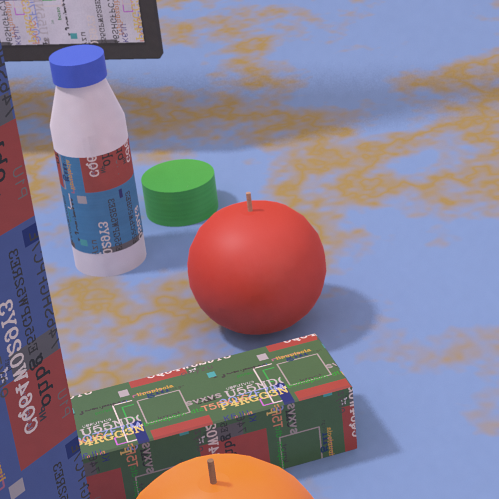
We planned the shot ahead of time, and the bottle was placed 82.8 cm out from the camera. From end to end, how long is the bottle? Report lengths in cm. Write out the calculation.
Distance from the camera ≈ 82.8 cm (given)
Edges: (74, 45), (113, 275)
Apparent size = sqrt((113 - 74)^2 + (275 - 45)^2) = 233 px
Focal length ≈ 1480 px
True size = distance from the camera * apparent size / focal length = 82.8 * 233 / 1480 = 13.0 cm
